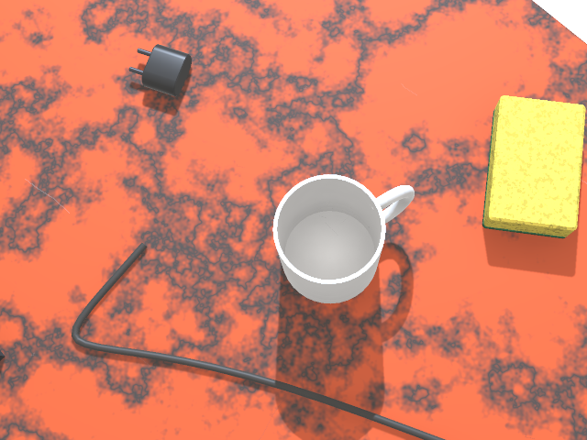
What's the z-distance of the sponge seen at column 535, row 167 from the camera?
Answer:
67.9 centimeters
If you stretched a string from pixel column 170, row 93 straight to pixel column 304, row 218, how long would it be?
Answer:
16.4 centimeters
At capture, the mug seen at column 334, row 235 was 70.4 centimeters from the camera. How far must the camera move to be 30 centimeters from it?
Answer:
40.4 centimeters
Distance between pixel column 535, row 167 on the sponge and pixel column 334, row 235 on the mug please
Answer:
17.4 centimeters
